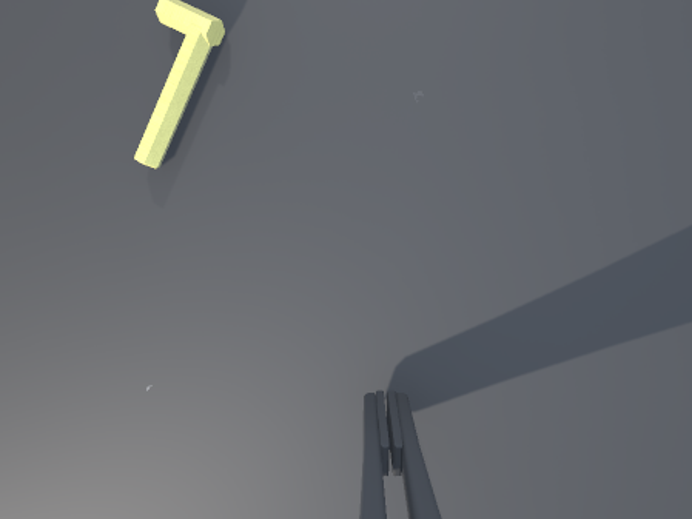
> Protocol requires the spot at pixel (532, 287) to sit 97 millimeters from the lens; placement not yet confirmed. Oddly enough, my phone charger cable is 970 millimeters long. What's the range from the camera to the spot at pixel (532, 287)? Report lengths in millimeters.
120 millimeters
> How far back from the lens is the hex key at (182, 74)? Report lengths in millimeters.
140 millimeters
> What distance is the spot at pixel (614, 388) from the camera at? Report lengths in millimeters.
116 millimeters
